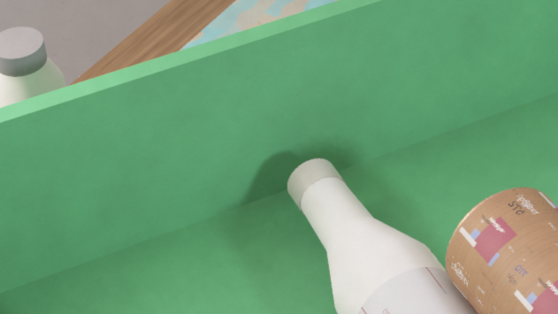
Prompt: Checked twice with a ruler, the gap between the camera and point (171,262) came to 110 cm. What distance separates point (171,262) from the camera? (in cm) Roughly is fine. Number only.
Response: 110

